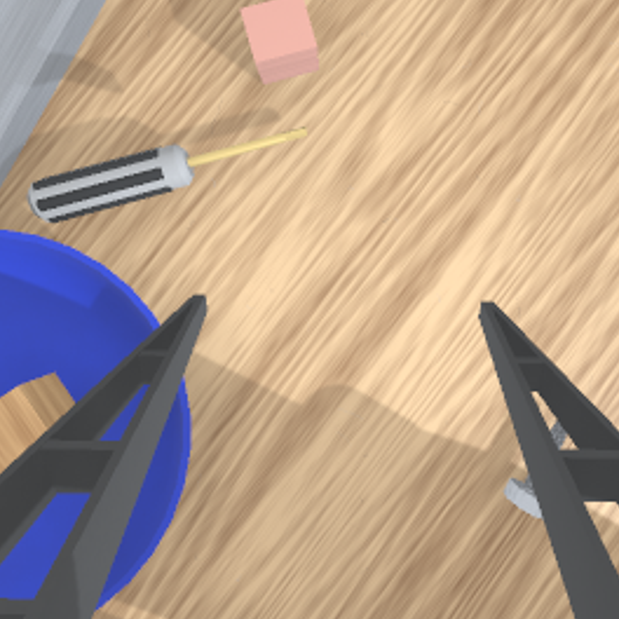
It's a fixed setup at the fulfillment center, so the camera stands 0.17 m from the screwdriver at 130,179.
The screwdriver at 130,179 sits 0.17 m from the camera.
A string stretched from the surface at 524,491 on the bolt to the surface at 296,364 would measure 0.088 m.
